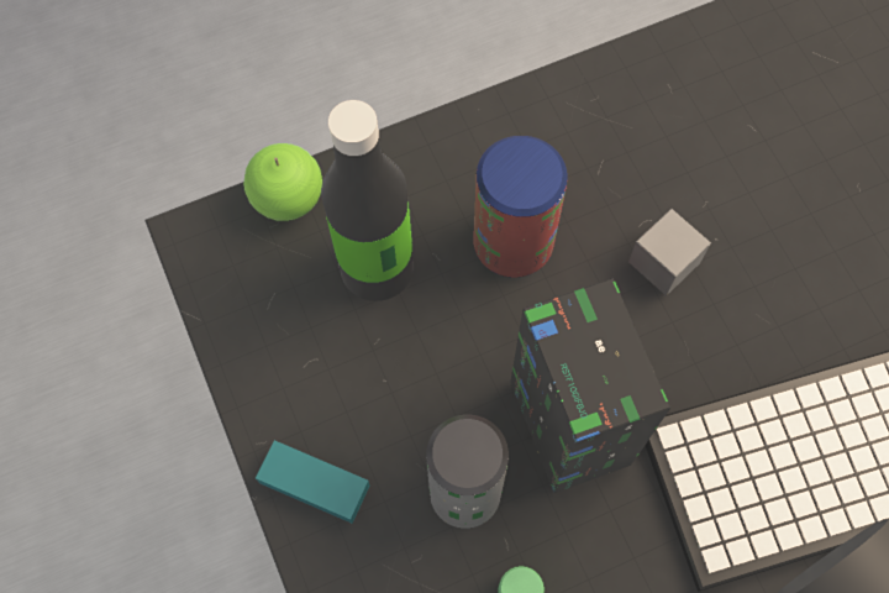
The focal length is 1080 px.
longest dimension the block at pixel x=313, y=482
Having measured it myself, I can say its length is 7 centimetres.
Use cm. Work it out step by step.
Real size ≈ 7.0 cm, as given
There's nothing to calculate: the length is 7.0 cm.
